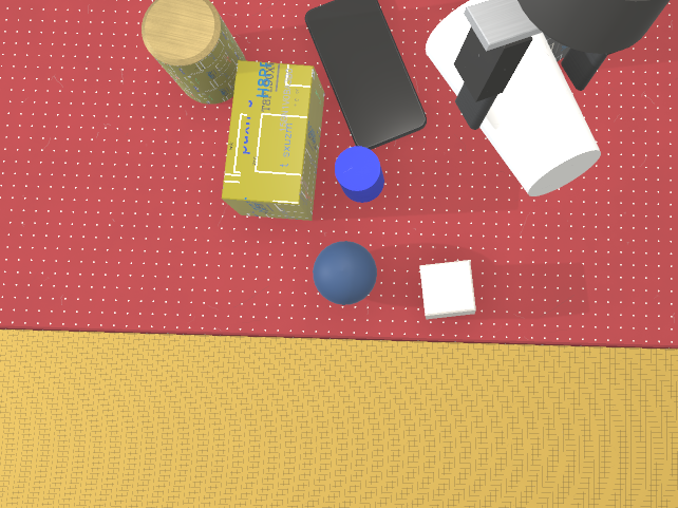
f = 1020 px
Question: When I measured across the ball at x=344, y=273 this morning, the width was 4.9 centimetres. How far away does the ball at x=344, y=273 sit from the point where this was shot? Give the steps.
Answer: Real size = 4.9 cm (given)
Edge pixels: (322, 295), (367, 250)
Size in the image = sqrt((367 - 322)**2 + (295 - 250)**2) = 64 px
Depth = focal length * real size / size in the image = 1020 * 4.9 / 64 = 78.1 cm
